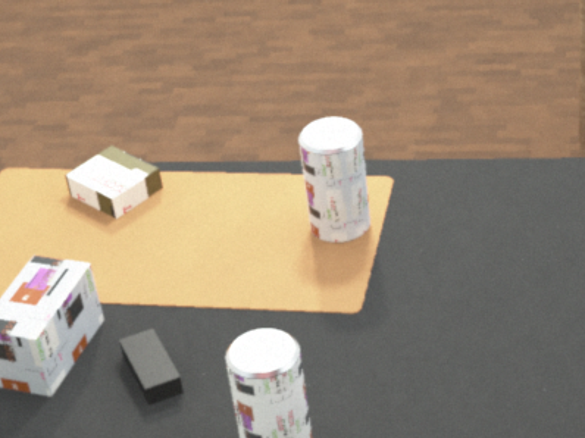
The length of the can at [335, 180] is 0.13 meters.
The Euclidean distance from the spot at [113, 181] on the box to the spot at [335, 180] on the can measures 0.28 meters.
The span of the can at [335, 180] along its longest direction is 0.13 meters.
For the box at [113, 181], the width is 0.08 meters.
